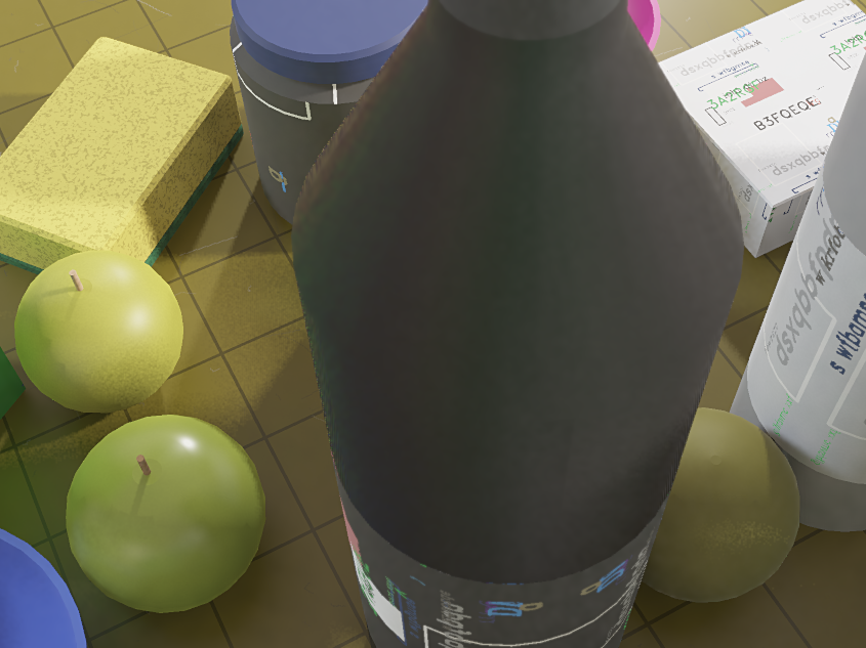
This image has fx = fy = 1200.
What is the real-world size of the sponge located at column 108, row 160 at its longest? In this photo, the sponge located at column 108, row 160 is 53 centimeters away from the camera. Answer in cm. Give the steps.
Distance from the camera ≈ 53.0 cm (your figure)
Edge pixels: (27, 269), (196, 66)
Size in pixels = √((196 − 27)² + (269 − 66)²) = 264 px
Physical size = distance from the camera × size in pixels / focal length = 53.0 × 264 / 1200 = 11.7 cm
